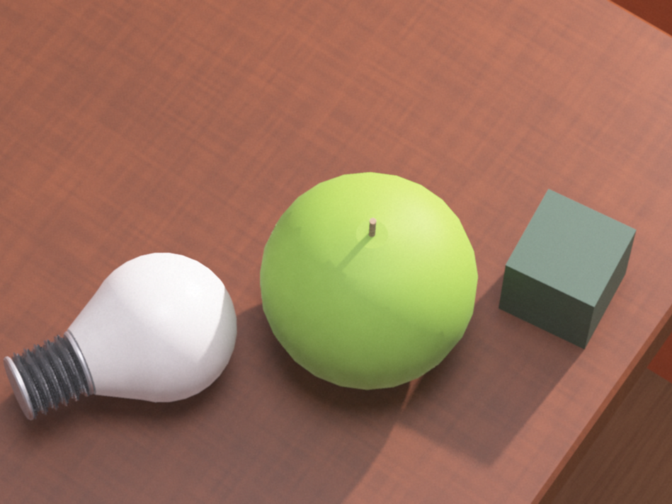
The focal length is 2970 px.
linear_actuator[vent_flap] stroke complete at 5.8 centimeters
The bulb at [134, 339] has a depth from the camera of 106.9 centimeters.
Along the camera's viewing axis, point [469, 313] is 108.5 centimeters out.
